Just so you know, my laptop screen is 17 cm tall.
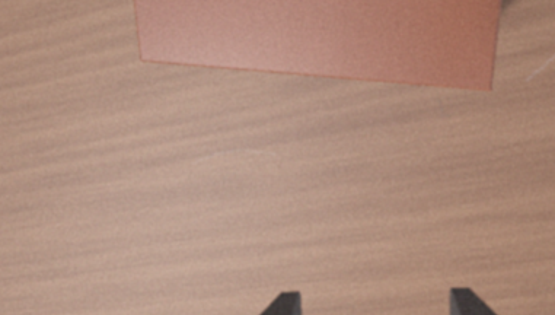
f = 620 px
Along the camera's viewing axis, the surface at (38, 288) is 27 cm out.
